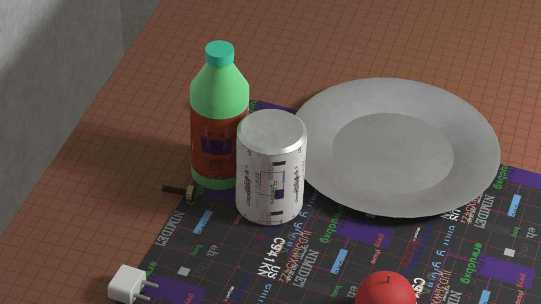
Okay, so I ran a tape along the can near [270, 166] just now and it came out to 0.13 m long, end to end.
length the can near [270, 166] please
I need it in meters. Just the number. 0.13
